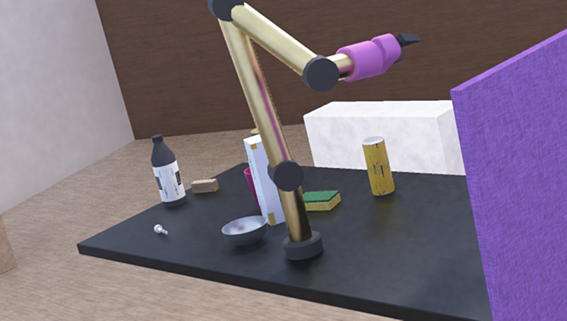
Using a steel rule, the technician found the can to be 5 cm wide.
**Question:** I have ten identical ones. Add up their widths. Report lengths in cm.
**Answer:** 50 cm

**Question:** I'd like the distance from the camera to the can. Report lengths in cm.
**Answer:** 210 cm

